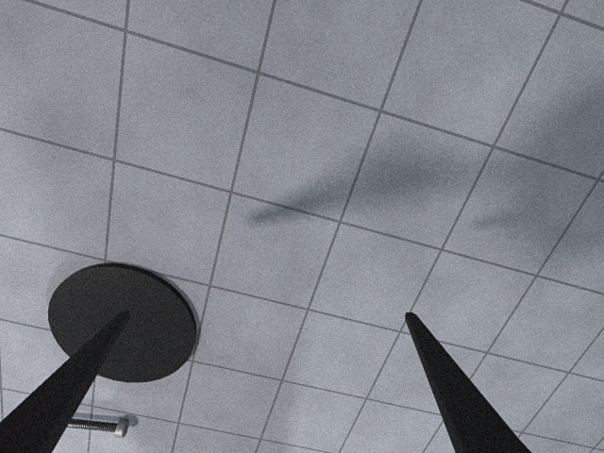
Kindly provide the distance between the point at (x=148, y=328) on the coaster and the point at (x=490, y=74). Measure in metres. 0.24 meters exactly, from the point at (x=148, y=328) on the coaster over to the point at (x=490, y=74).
0.24 meters
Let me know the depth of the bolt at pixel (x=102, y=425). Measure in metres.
0.26 meters
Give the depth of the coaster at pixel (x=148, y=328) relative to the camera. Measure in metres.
0.23 meters
